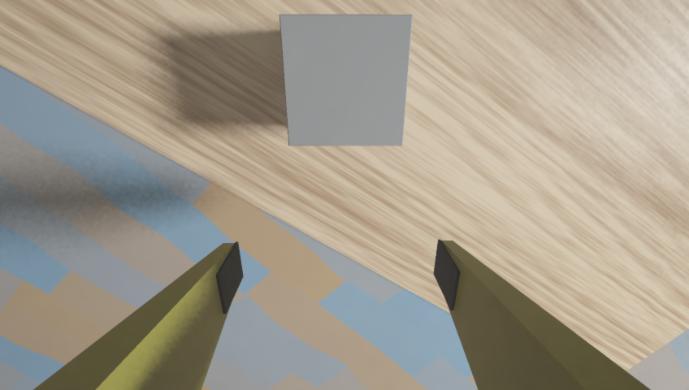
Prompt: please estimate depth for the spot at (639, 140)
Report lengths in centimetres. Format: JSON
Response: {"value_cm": 18}

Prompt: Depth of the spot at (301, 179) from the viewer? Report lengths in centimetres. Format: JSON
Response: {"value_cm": 19}

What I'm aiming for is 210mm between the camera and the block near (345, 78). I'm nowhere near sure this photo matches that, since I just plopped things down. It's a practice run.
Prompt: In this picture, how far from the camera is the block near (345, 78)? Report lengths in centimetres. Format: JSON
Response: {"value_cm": 12}

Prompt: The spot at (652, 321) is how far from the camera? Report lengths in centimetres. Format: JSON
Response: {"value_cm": 23.5}

